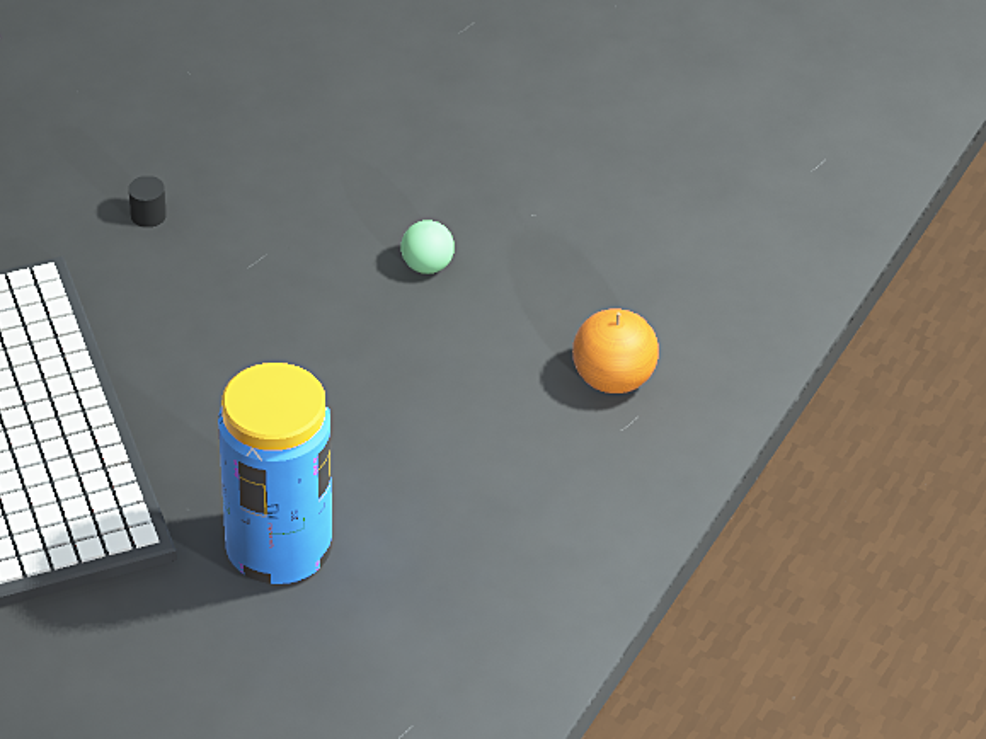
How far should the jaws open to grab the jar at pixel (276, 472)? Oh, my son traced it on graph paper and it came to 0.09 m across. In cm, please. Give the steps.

Physical span = 9.0 cm (your figure)
So the width is 9.0 cm.
